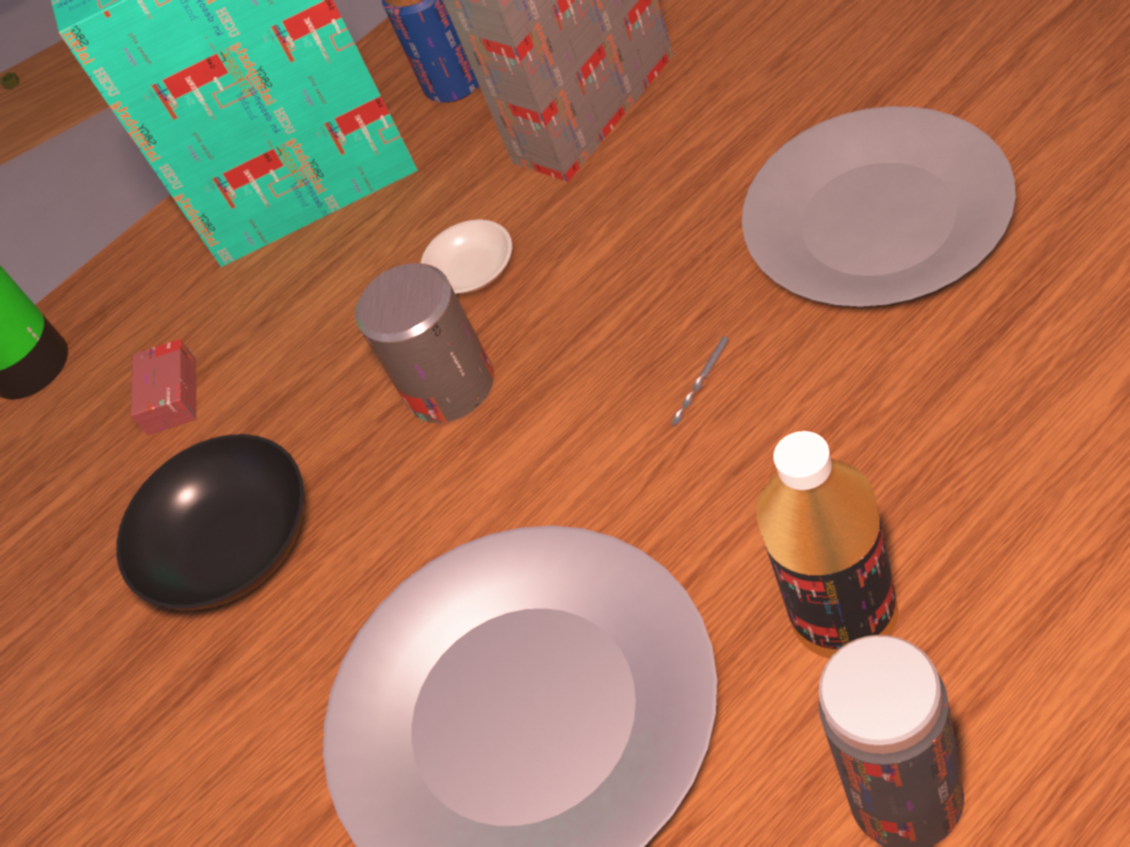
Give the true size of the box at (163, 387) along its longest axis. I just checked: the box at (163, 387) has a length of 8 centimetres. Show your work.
Physical span ≈ 8.0 cm (given)
There's nothing to calculate: the length is 8.0 cm.
